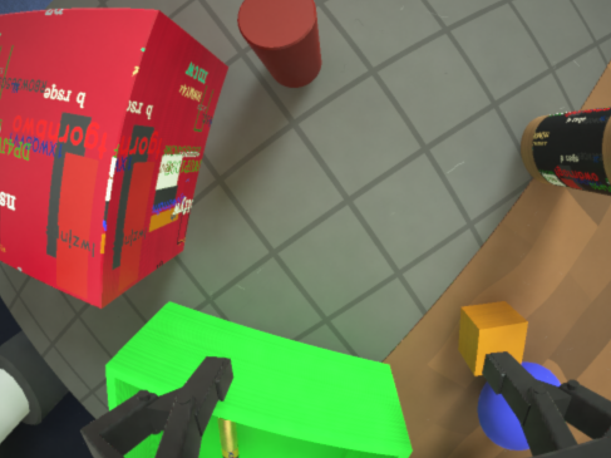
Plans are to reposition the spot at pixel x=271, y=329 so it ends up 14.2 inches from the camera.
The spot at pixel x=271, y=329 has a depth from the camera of 9 inches.
